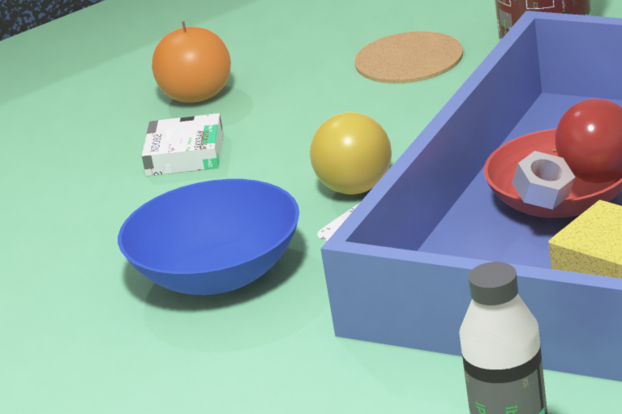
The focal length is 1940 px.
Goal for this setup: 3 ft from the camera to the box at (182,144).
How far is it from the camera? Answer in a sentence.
The depth of the box at (182,144) is 5.4 ft.
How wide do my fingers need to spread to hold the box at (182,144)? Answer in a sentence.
The width of the box at (182,144) is 0.2 ft.
